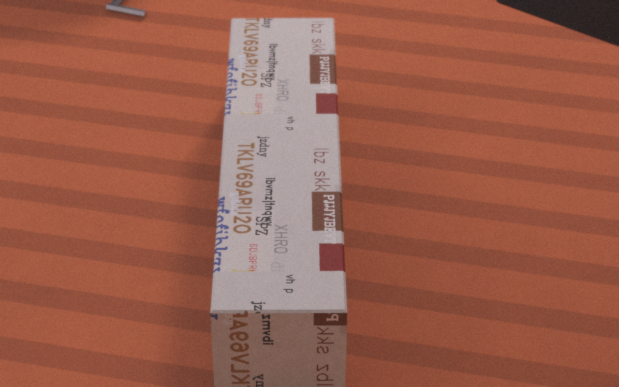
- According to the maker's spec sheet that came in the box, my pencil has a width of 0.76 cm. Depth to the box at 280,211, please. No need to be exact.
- ~51 cm.
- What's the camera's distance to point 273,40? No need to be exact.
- ~60 cm.
